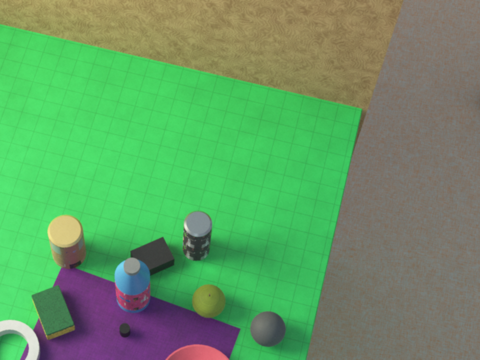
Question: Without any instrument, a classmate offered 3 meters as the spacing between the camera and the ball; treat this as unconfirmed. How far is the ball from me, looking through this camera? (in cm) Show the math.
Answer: Actual size: about 6.5 cm
Opposite edges: (252, 336), (283, 321)
Size in the image = sqrt((283 - 252)^2 + (336 - 321)^2) = 34 px
Focal length: about 1230 px
Depth = focal length * actual size / size in the image = 1230 * 6.5 / 34 = 235.1 cm
